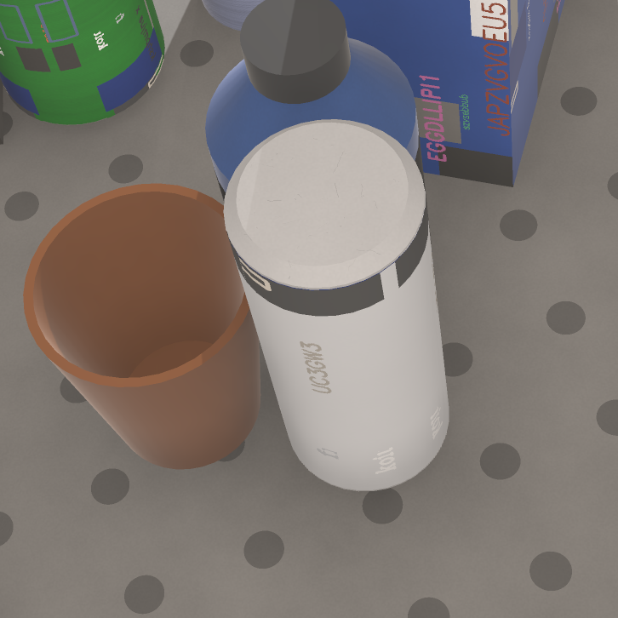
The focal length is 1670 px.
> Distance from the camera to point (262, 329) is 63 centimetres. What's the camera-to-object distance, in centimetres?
63
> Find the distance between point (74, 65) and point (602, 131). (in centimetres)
25.6
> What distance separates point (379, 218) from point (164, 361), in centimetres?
21.5
